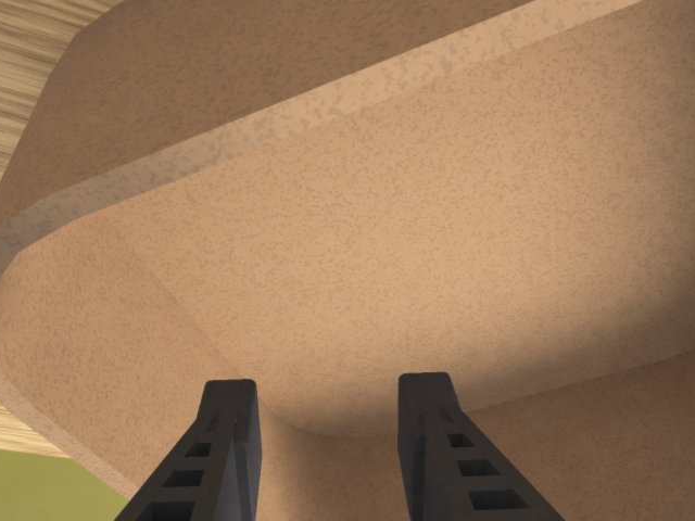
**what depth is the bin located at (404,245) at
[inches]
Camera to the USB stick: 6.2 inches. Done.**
~9.6 inches

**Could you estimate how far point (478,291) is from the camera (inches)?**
~10.4 inches

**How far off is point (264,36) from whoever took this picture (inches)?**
~5.1 inches

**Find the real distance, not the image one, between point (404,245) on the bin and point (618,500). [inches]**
~5.3 inches

